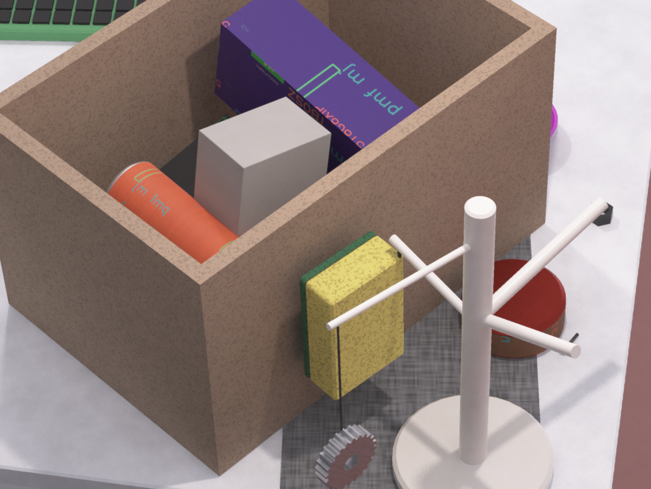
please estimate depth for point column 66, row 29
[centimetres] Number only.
211
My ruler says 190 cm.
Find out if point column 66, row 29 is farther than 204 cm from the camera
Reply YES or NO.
NO
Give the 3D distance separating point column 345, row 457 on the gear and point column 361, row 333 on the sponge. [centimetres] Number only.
12
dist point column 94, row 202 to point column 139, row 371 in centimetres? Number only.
15
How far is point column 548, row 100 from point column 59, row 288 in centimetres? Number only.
38
